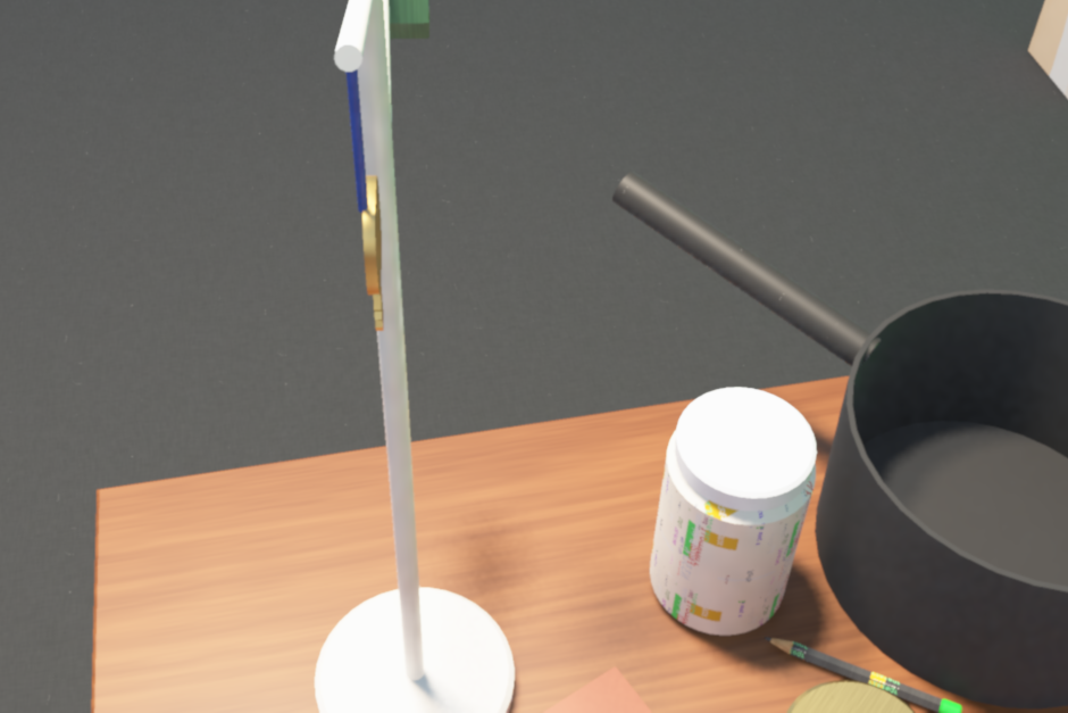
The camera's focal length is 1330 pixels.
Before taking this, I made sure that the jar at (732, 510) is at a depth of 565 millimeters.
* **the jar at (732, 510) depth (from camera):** 565 millimeters.
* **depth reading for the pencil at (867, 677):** 610 millimeters.
